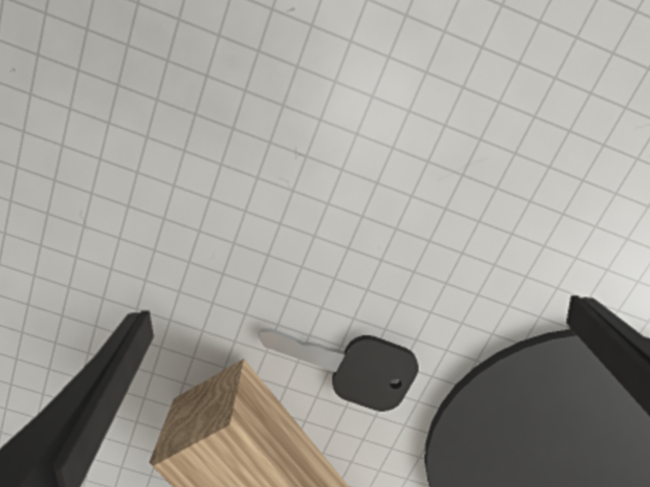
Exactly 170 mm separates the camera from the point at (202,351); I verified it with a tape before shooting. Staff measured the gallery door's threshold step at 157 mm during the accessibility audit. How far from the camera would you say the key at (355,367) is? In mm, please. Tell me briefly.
The camera is 170 mm from the key at (355,367).
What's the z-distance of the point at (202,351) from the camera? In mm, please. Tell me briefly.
170 mm from the camera.
